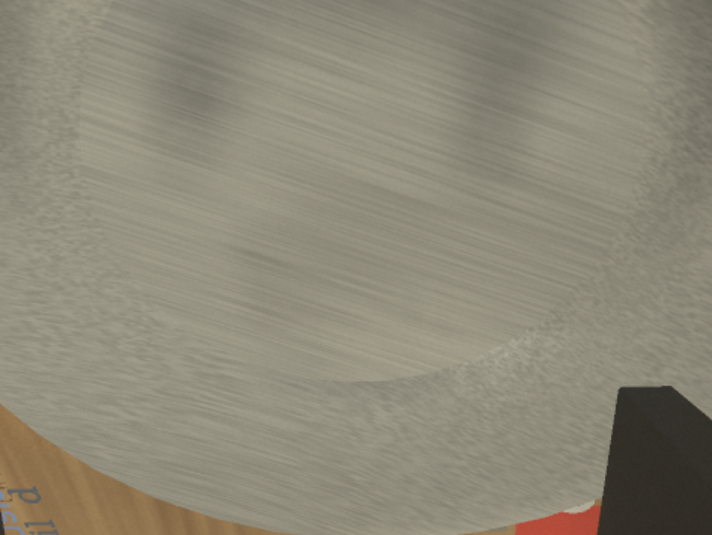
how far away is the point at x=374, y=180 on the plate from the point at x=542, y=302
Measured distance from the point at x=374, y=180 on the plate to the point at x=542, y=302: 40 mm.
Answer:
40 mm, as you mentioned.
